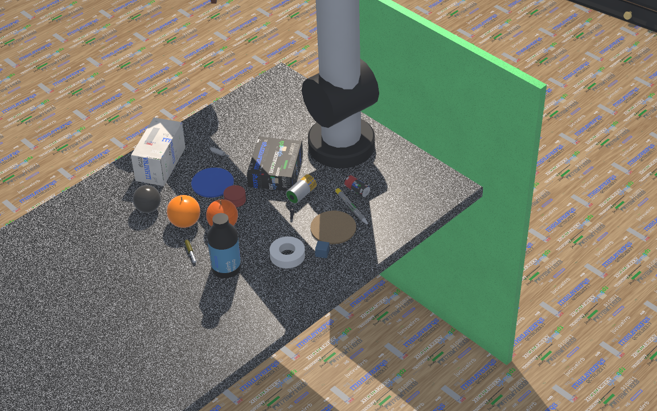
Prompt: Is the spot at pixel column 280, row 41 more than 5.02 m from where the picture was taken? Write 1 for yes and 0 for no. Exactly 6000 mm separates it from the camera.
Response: 1

